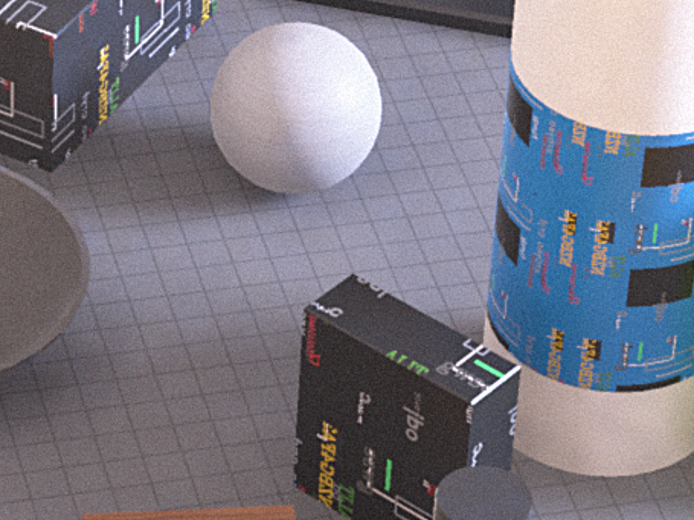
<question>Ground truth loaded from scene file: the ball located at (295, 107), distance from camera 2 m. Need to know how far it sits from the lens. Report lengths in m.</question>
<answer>2</answer>
